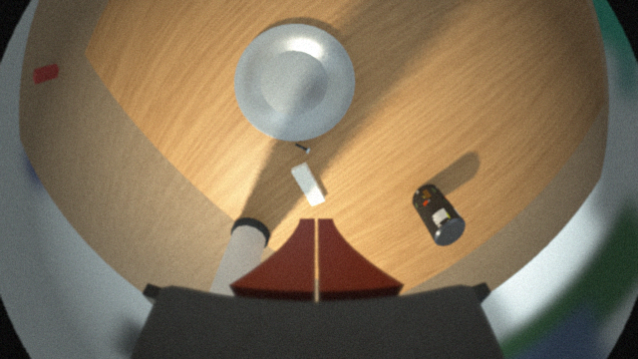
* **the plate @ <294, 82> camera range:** 12 inches
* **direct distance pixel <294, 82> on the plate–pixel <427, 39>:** 9 inches
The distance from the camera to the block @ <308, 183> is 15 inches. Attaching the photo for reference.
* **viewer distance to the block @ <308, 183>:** 15 inches
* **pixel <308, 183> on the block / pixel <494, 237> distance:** 108 inches
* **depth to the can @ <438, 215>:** 13 inches
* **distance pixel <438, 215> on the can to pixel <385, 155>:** 6 inches
